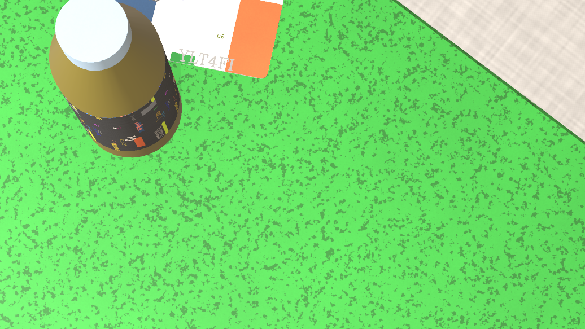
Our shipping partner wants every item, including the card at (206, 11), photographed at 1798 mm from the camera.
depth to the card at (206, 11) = 819 mm
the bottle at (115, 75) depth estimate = 693 mm
